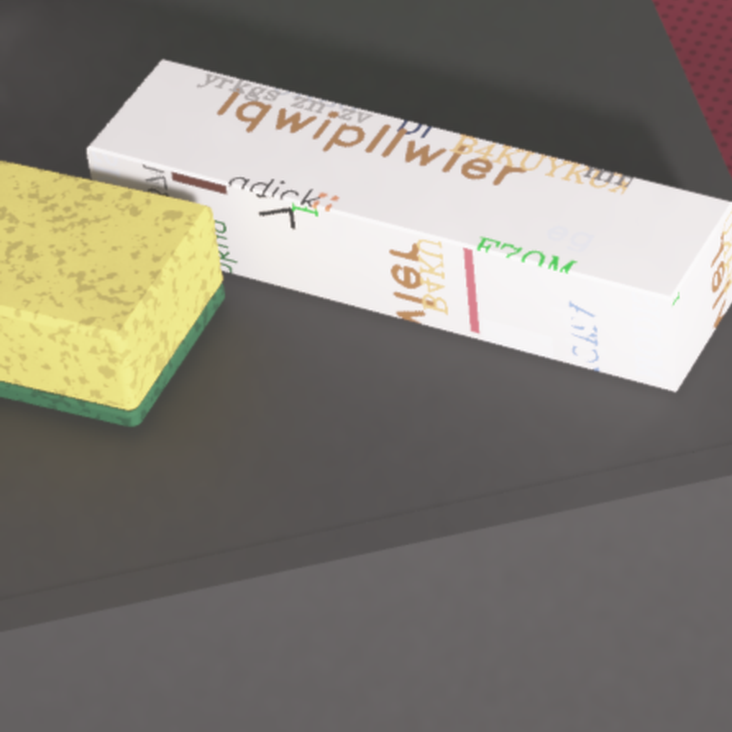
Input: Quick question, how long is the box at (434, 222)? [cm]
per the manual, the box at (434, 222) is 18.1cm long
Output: 18.1
